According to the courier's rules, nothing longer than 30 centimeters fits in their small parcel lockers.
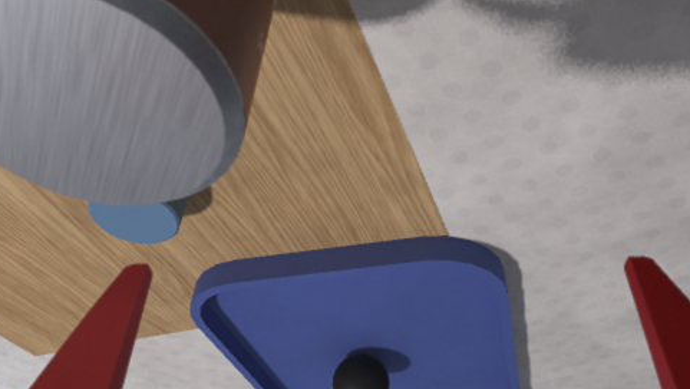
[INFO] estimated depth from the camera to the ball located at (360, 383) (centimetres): 43
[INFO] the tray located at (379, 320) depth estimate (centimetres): 42
